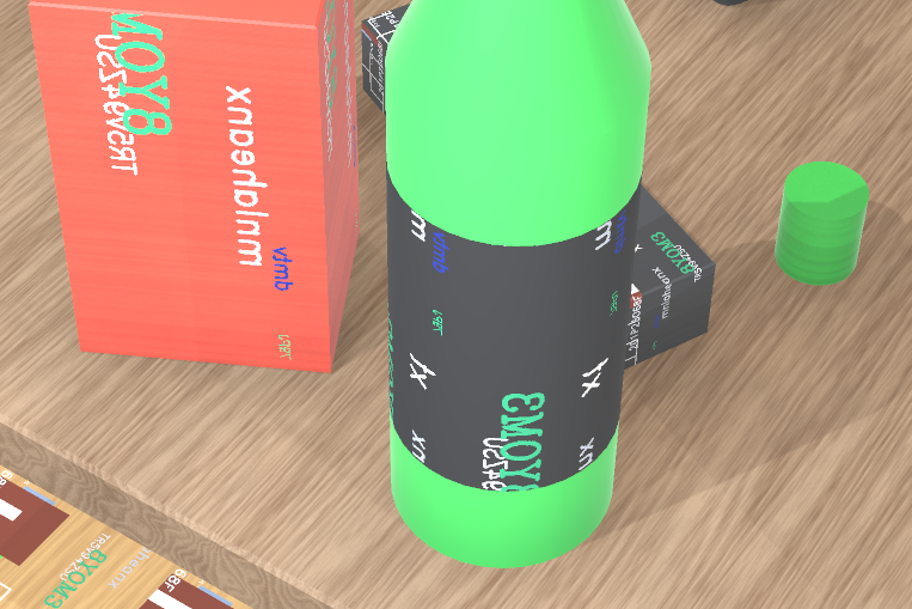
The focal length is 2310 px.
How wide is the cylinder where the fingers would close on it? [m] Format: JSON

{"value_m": 0.031}

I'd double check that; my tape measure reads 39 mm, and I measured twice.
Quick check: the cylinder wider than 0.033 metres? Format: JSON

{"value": true}

